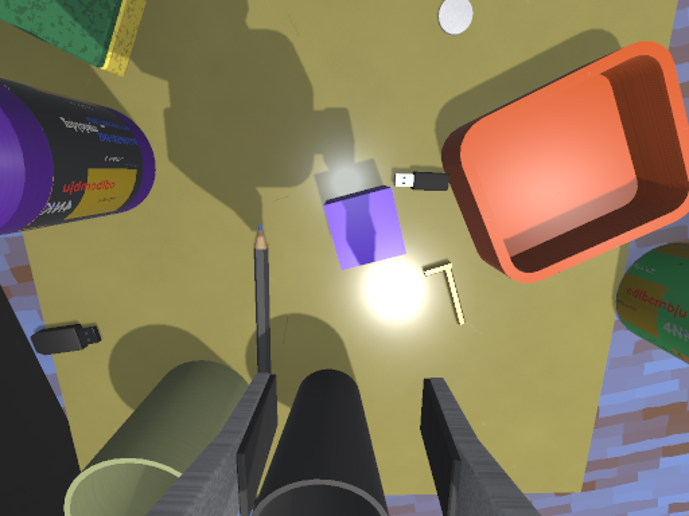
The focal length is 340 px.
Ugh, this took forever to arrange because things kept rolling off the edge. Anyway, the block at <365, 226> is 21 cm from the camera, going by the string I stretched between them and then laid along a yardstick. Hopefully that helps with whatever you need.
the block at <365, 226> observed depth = 21 cm
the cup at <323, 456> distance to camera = 18 cm
